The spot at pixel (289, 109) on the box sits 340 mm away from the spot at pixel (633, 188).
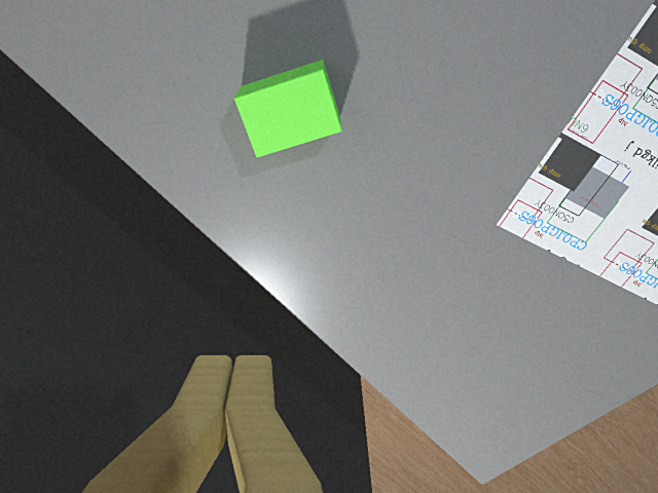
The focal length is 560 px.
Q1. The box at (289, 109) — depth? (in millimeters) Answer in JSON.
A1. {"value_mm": 452}

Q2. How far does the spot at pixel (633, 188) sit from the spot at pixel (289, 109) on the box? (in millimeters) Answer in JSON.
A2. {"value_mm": 340}

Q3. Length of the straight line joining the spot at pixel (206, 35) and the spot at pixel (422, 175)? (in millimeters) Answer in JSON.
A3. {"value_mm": 229}

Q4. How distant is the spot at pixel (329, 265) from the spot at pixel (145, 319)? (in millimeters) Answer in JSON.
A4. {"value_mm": 273}

